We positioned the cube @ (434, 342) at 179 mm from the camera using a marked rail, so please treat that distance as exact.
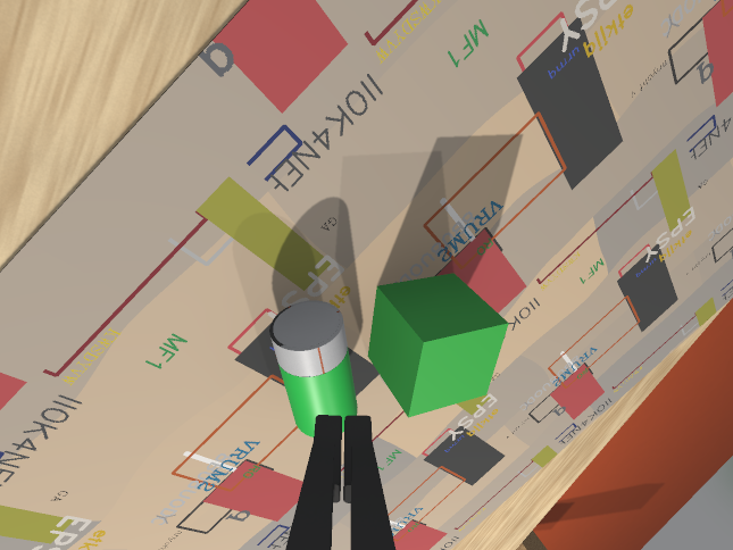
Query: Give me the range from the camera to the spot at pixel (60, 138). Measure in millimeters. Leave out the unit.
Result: 131
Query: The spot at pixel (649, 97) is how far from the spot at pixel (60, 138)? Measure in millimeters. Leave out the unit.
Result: 225
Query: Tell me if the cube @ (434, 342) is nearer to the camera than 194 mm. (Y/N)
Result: Y.
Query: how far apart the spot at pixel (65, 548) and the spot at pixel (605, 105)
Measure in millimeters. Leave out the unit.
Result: 295
